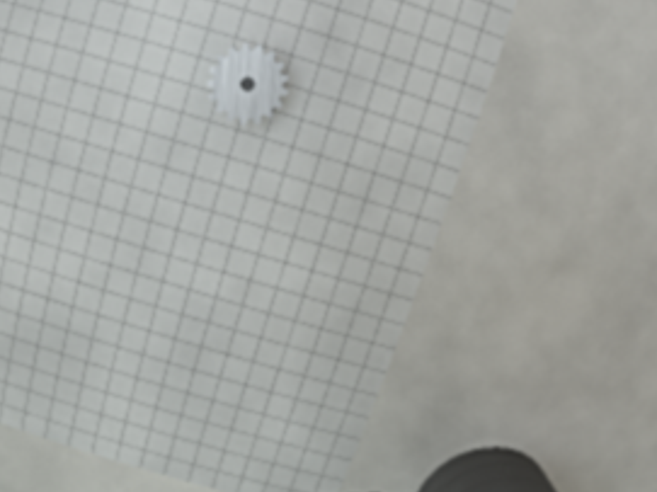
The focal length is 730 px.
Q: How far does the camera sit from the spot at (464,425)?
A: 31.8 cm
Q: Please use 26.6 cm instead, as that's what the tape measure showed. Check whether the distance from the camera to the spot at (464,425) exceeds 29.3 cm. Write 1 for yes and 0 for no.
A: 0
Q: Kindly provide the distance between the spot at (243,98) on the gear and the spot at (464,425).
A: 14.4 cm
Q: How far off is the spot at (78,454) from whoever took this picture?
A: 25.8 cm
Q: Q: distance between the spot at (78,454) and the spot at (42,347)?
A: 4.5 cm
